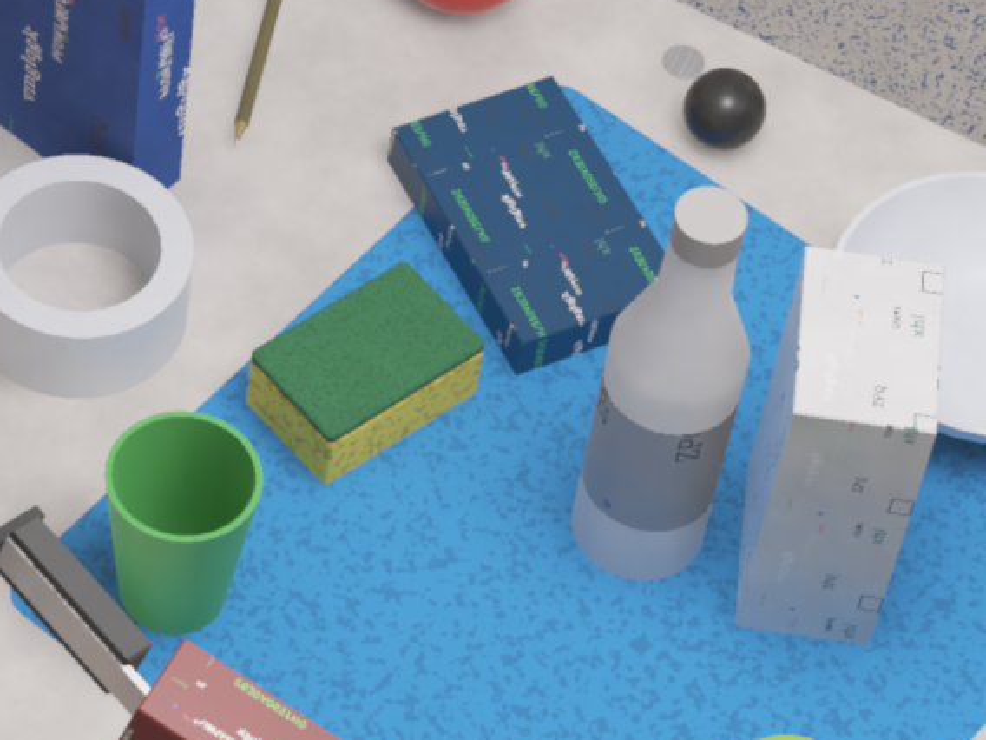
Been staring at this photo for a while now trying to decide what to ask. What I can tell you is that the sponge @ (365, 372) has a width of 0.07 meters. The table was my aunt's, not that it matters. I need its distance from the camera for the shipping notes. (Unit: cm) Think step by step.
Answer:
Physical size ≈ 7.0 cm (given)
Edges: (326, 307), (404, 435)
Size in pixels = √((404 − 326)² + (435 − 307)²) = 150 px
Focal length ≈ 4720 px
Depth = focal length × physical size ÷ size in pixels = 4720 × 7.0 ÷ 150 = 220.3 cm
